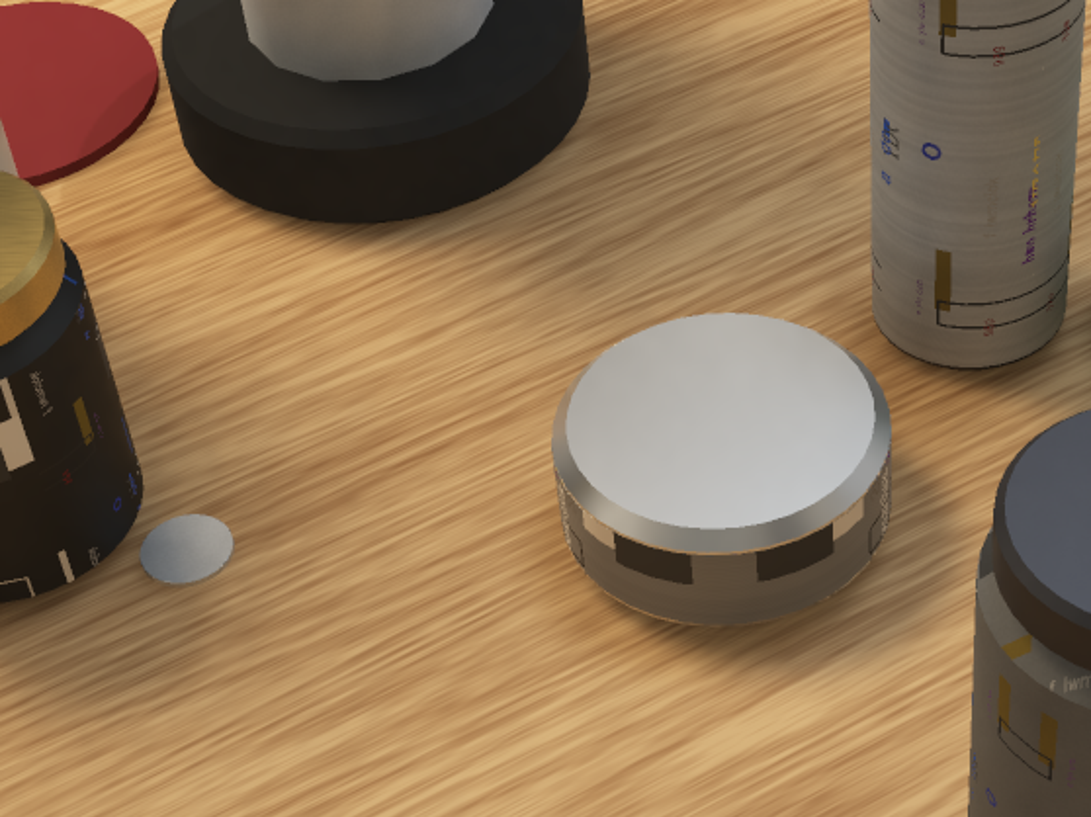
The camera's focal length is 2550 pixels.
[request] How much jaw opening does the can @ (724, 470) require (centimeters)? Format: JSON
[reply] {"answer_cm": 8.2}
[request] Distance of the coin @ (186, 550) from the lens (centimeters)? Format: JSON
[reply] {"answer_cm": 66.2}
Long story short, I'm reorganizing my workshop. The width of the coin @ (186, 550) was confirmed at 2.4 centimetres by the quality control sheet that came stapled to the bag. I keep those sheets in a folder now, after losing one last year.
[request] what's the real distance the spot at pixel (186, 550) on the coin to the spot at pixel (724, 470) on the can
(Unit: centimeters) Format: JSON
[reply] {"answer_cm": 14.5}
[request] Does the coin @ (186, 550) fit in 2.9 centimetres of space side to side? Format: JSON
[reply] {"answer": true}
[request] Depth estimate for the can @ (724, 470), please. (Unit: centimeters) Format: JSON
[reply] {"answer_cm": 62.2}
